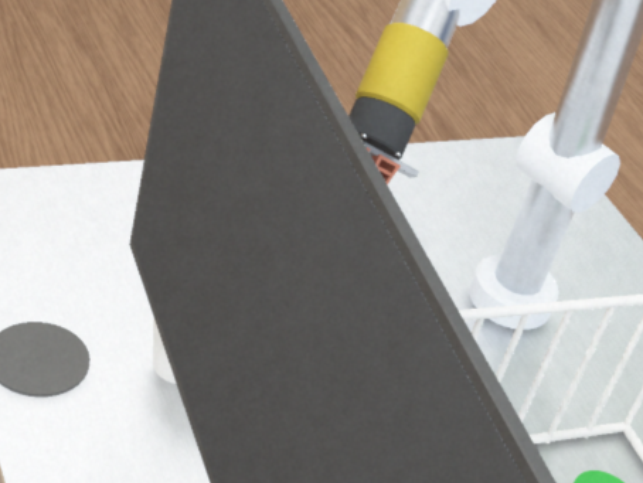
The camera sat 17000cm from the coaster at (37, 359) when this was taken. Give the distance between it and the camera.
I think there's been a mix-up: it looks like 123.1cm, not 17000cm.

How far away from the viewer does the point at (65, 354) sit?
around 124.3cm

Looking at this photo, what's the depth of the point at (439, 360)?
around 63.5cm

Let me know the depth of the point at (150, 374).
around 125.3cm

